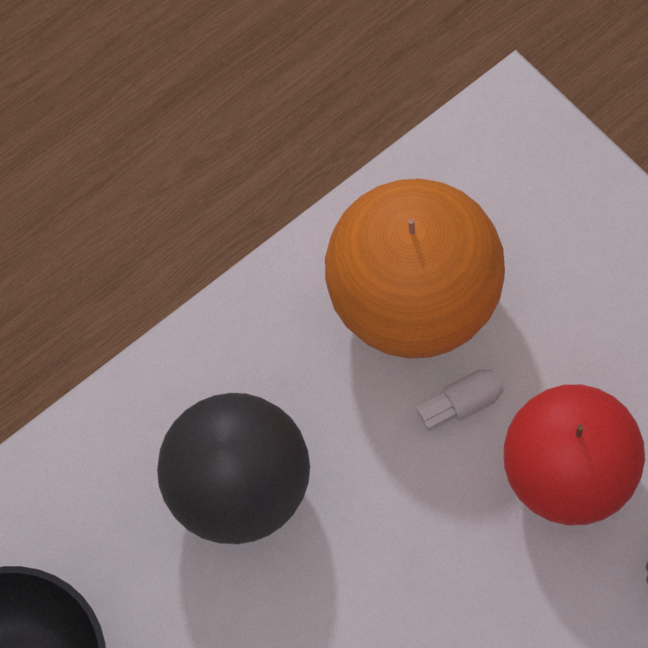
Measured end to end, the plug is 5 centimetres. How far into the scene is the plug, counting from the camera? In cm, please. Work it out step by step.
Real size ≈ 5.0 cm (from the question)
Edge pixels: (422, 420), (498, 380)
Size in the image = √((498 - 422)² + (420 - 380)²) = 86 px
Focal length ≈ 1400 px
Depth = focal length × real size / size in the image = 1400 × 5.0 / 86 = 81.4 cm
